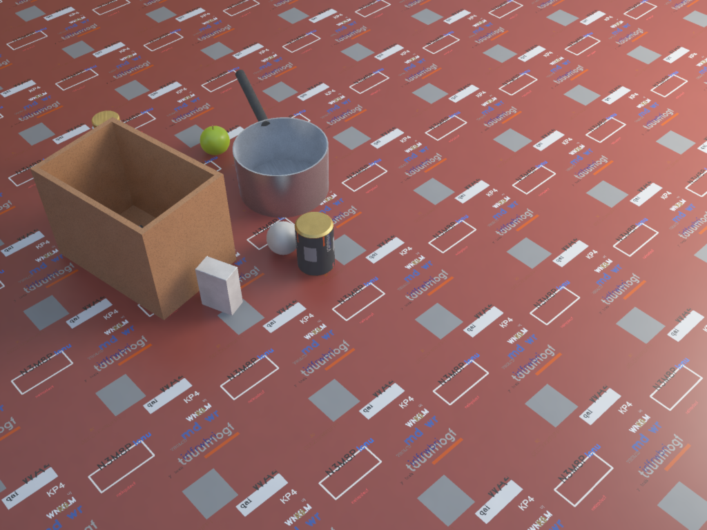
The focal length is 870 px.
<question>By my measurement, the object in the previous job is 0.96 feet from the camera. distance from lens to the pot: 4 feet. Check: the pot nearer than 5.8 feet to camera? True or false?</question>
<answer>true</answer>
